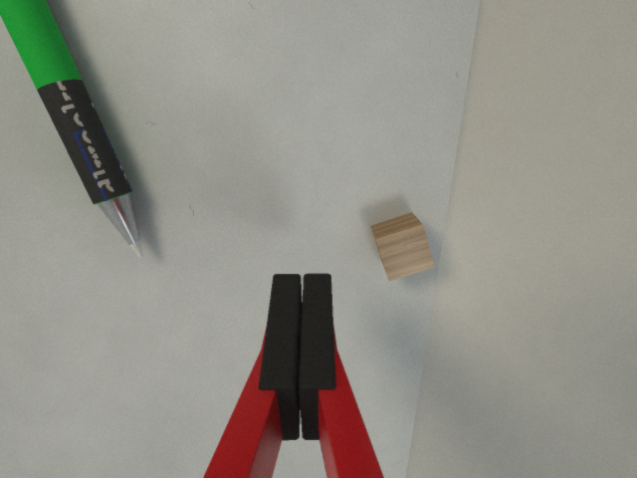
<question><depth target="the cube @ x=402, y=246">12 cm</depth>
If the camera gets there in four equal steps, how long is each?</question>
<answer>3 cm</answer>
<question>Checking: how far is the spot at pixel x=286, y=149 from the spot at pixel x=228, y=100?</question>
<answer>2.3 cm</answer>
